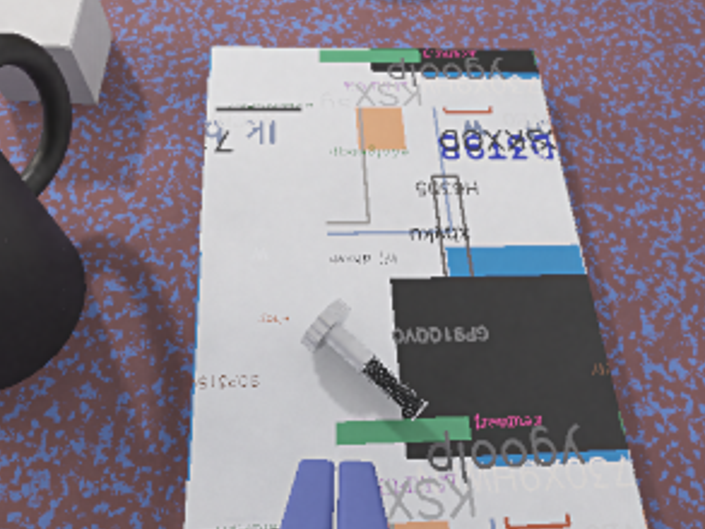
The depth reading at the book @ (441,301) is 23 cm.
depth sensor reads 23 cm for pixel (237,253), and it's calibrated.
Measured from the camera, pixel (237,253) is 23 cm away.
